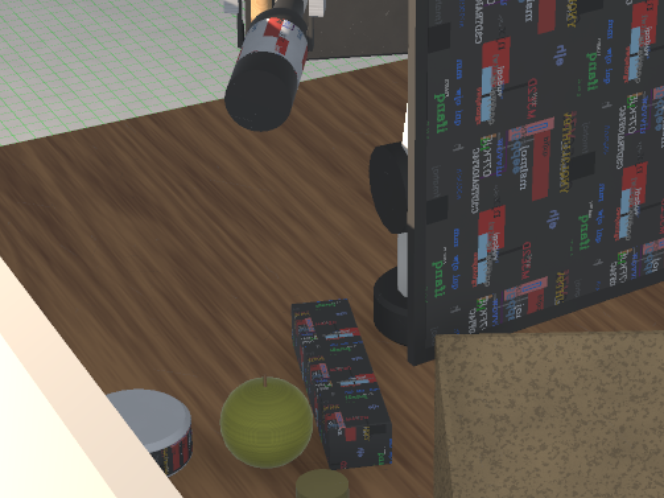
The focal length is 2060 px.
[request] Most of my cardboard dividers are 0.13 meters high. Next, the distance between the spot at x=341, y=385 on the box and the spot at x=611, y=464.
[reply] ~0.24 meters
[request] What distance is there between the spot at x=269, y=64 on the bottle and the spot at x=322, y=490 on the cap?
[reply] 0.48 meters or so.
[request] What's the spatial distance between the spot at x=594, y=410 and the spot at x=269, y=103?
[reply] That's roughly 0.54 meters.
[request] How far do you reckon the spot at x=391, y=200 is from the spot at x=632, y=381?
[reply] My estimate is 0.32 meters.
